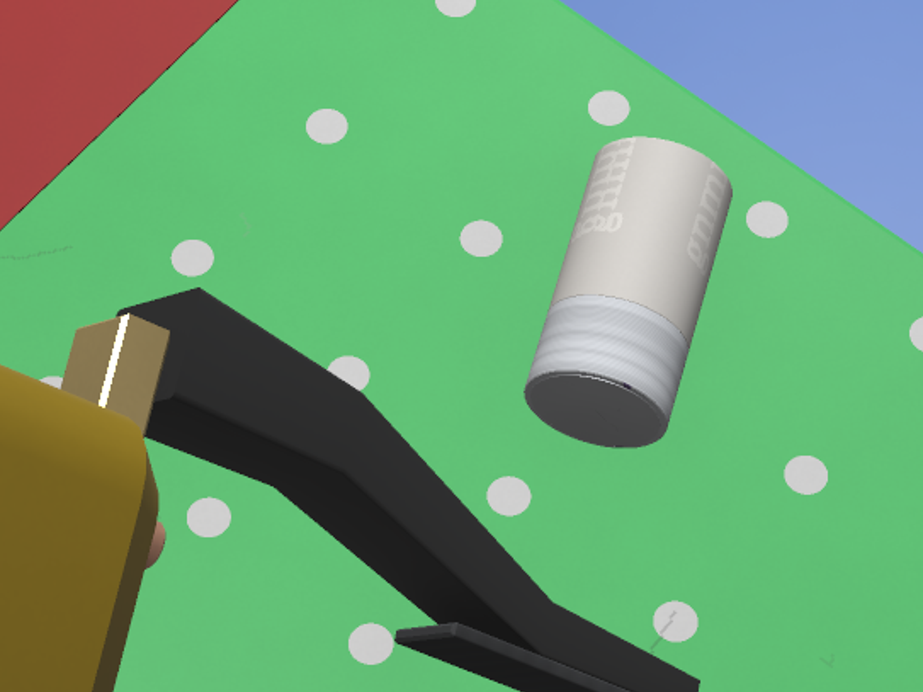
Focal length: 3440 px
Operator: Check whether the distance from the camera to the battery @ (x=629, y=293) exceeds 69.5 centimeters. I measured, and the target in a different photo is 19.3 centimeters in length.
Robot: No
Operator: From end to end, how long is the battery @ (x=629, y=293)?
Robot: About 5.6 centimeters
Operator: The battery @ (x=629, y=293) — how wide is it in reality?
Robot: About 2.6 centimeters
